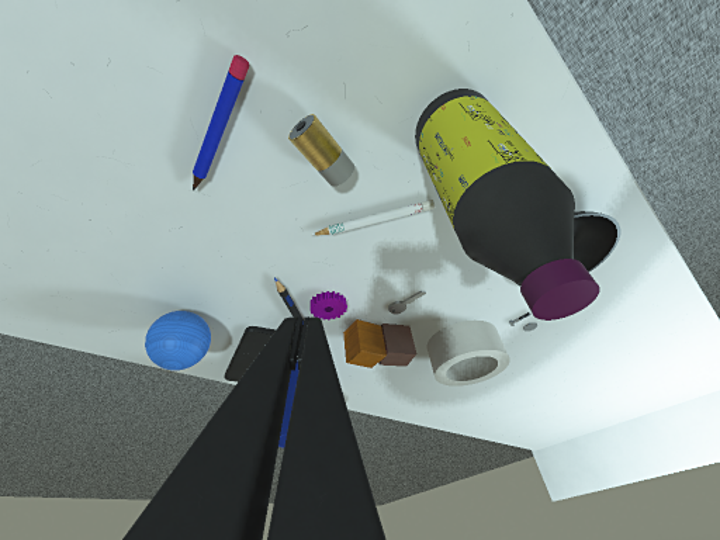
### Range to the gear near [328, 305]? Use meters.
0.412

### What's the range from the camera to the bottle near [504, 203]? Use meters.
0.173

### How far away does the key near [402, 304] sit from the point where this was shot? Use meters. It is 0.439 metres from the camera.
0.439

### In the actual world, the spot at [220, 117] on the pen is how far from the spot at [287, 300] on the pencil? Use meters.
0.212

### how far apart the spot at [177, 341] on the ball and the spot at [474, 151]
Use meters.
0.338

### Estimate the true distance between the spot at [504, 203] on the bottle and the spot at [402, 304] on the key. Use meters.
0.278

